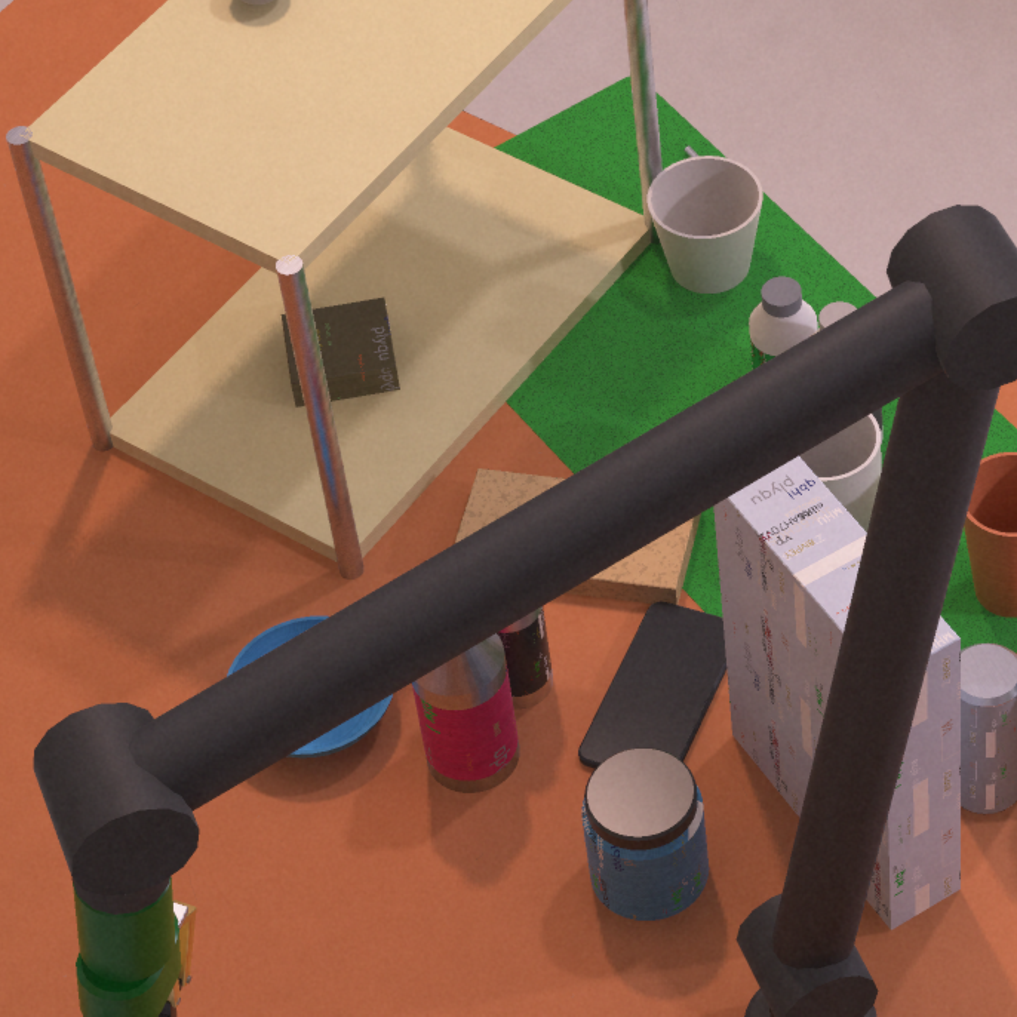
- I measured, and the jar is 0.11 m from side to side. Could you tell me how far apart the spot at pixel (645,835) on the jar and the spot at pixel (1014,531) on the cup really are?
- Straight line: 0.56 m.
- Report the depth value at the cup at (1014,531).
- The depth is 3.58 m.
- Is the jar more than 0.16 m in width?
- No
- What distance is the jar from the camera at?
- Depth: 3.24 m.
